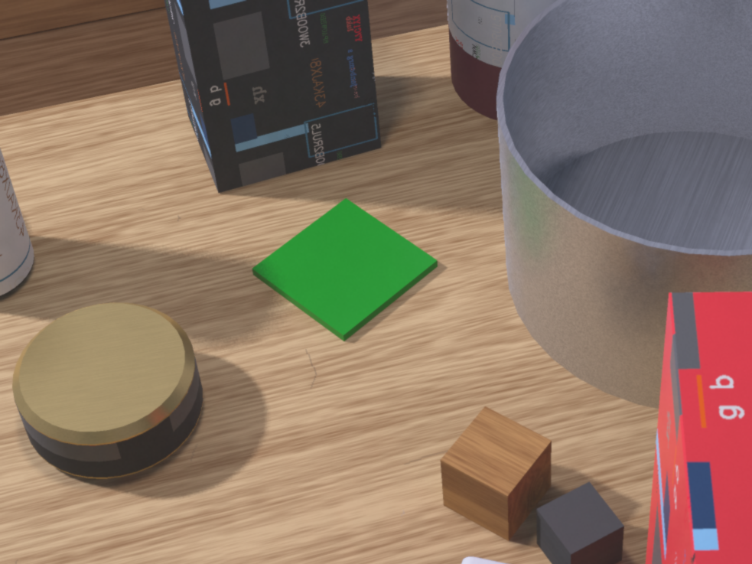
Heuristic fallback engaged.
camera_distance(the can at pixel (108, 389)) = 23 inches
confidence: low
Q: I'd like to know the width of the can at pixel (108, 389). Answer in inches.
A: 3.3
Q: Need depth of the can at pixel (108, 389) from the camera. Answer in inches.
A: 31.6
